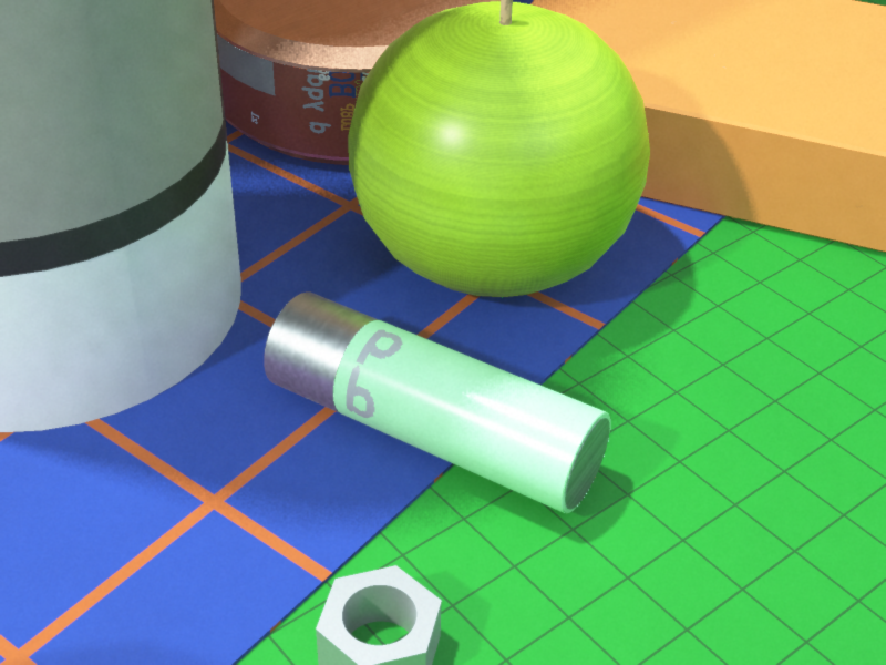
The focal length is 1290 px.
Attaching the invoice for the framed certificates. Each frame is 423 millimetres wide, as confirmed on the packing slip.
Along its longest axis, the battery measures 72 millimetres.
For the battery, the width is 20 millimetres.
